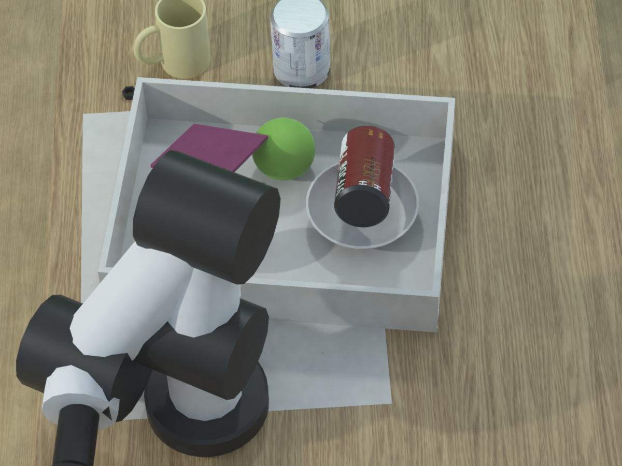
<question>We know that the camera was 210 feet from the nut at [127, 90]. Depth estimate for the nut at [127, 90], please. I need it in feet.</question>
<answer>About 8.7 feet, going by the photo. Is 210 feet a typo?</answer>
